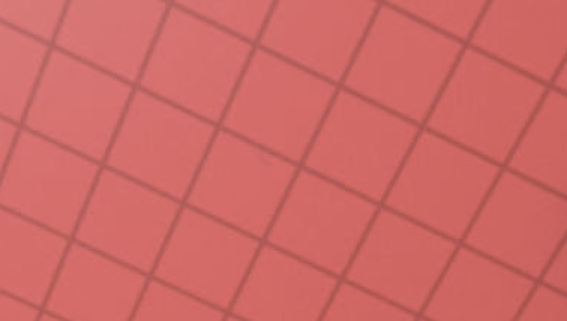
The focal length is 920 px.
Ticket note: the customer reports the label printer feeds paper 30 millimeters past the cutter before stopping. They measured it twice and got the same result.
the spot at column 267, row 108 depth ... 132 millimeters
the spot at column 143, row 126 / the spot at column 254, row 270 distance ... 27 millimeters
